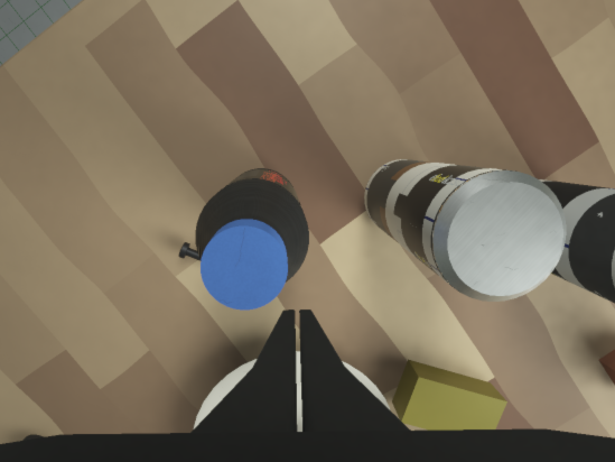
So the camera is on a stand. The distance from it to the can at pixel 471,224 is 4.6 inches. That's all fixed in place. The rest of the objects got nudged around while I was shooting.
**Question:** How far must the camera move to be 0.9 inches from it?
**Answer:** 3.7 inches

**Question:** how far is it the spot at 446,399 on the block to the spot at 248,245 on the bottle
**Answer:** about 6.9 inches

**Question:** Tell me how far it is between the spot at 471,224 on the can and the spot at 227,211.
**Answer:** about 2.8 inches

